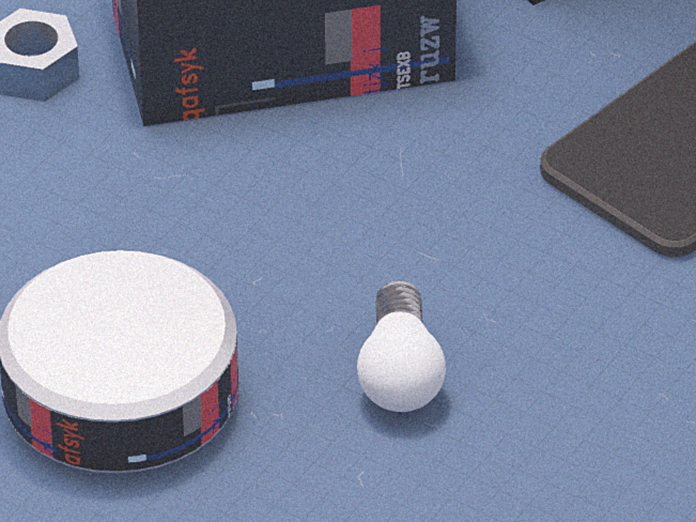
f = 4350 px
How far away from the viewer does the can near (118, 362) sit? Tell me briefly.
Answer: Approximately 5 ft.
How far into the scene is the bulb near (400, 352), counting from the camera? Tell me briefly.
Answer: 5.1 ft or so.
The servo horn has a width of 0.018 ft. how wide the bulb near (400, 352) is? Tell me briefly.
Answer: Somewhere near 0.1 ft.
